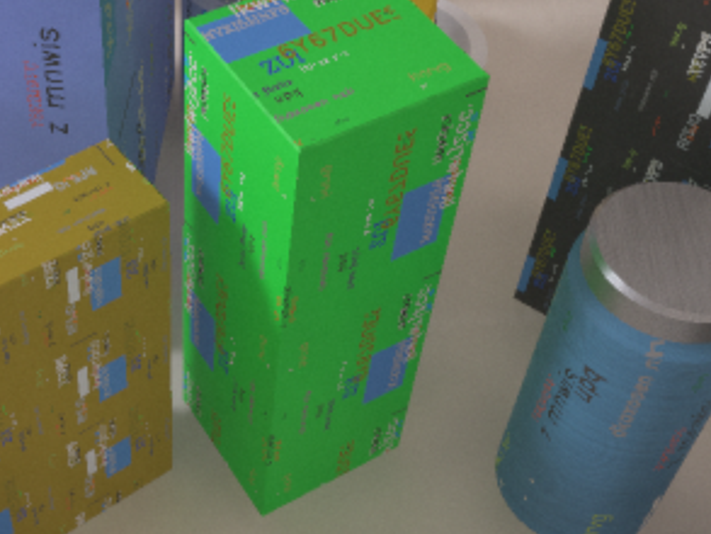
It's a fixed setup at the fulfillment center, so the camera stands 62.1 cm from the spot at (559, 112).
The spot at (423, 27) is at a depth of 35.3 cm.
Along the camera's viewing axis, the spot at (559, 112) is 62.1 cm out.
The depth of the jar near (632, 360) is 37.8 cm.
